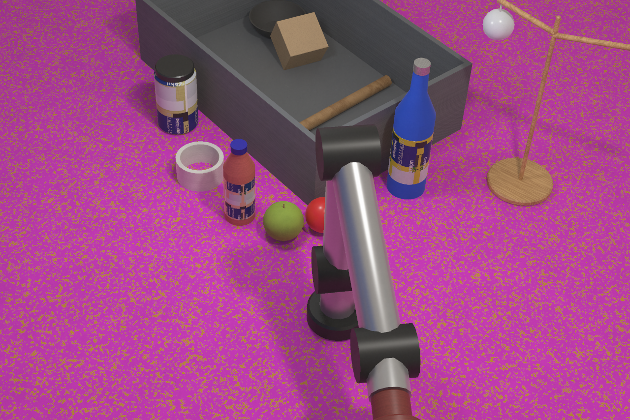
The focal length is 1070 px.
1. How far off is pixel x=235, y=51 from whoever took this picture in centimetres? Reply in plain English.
Roughly 240 cm from the viewpoint.
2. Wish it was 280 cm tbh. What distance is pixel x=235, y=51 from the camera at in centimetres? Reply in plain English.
The camera is 240 cm from pixel x=235, y=51.
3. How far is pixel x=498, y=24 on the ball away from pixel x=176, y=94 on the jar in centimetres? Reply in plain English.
Straight line: 64 cm.
